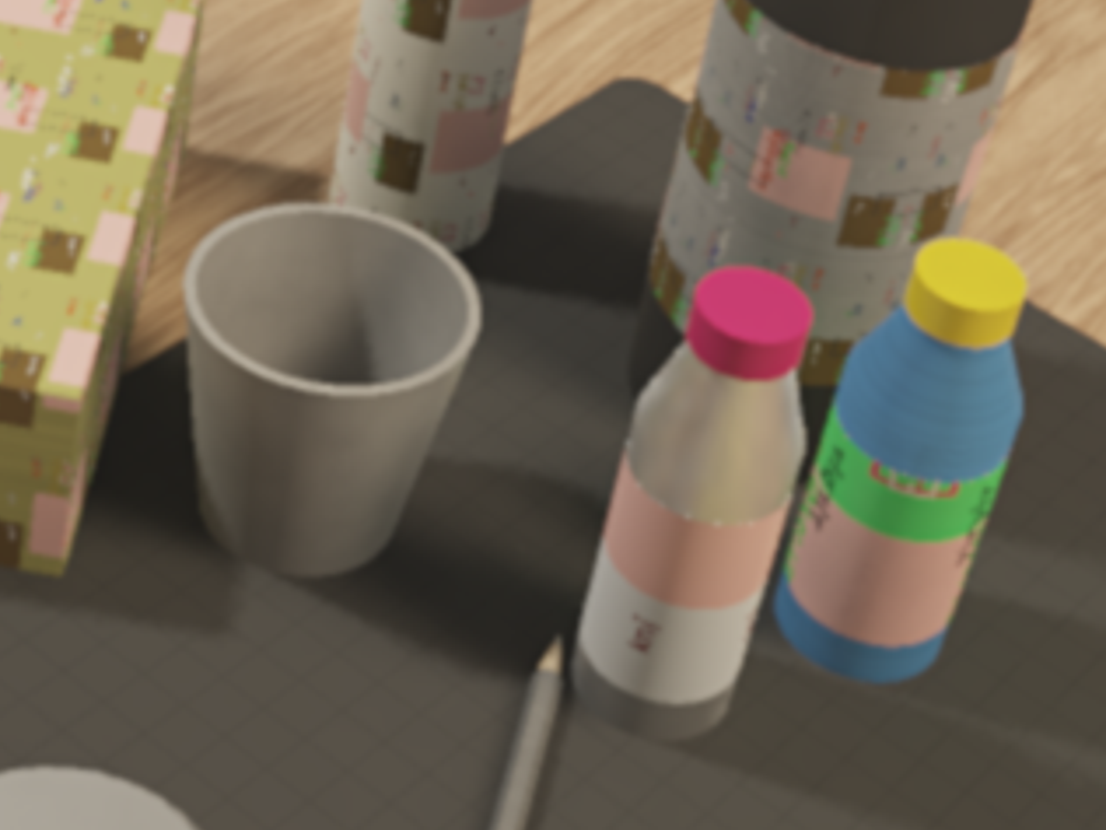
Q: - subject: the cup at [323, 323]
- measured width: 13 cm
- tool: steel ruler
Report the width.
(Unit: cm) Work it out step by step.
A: Real size = 13.0 cm, as given
No estimate is needed, so the answer is 13.0 cm.
